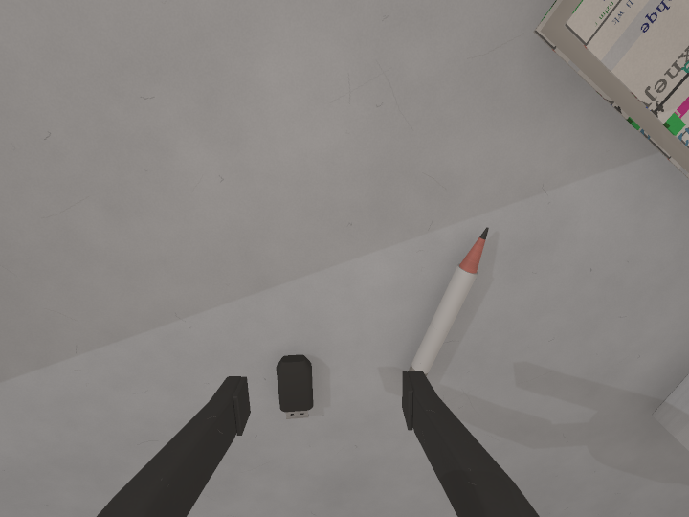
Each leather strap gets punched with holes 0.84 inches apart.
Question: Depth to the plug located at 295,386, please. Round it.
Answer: 9 inches

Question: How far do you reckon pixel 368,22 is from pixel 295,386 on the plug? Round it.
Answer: 7 inches

